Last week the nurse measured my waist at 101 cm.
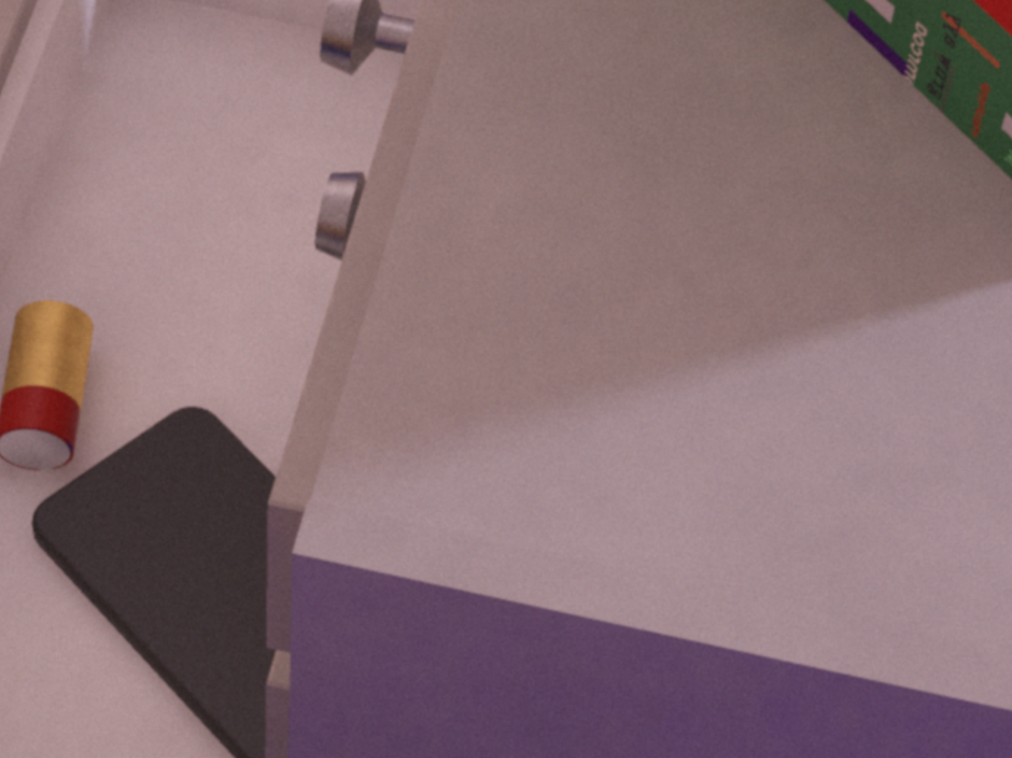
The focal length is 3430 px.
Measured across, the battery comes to 2.5 cm.
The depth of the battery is 110.3 cm.
